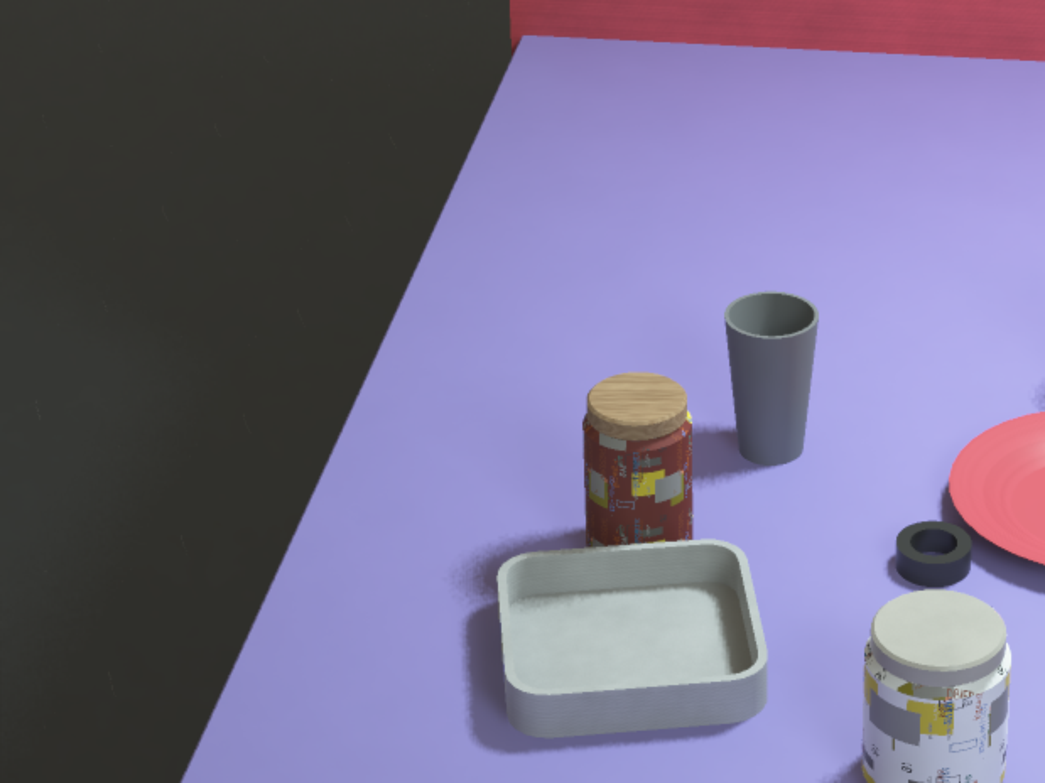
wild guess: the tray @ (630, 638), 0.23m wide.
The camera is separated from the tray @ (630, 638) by 1.85m.
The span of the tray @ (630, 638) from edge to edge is 0.17m.
